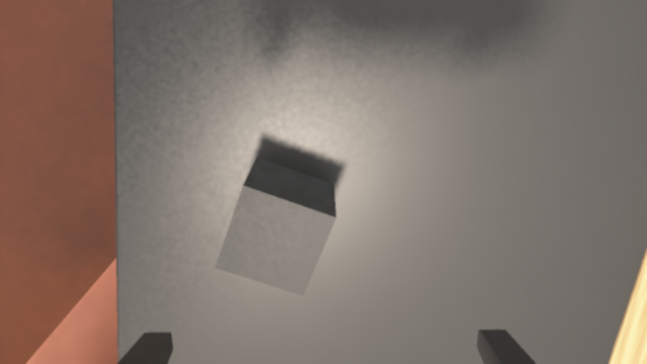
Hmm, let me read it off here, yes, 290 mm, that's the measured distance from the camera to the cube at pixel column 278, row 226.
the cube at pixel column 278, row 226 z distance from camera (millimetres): 290
